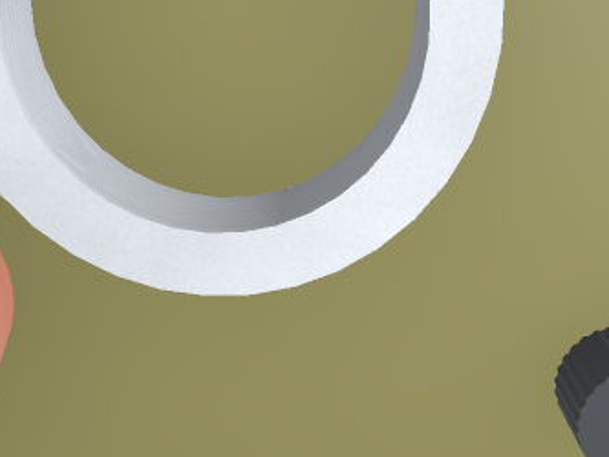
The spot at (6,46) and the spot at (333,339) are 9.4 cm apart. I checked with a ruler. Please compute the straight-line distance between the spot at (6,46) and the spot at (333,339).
9.4 cm.
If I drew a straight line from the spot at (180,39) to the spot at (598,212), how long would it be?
9.7 cm.
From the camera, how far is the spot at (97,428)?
22.9 cm.
